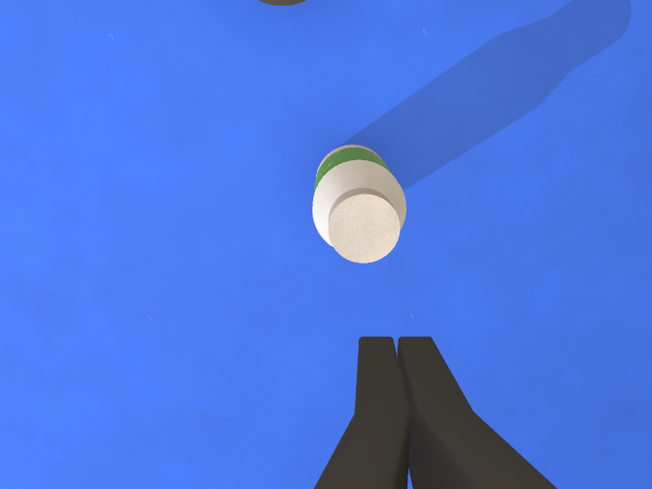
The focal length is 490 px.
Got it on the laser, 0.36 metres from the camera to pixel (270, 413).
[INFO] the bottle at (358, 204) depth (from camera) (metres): 0.202
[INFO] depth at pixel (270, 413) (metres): 0.36
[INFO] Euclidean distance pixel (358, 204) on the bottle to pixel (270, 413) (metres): 0.218
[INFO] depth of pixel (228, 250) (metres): 0.321
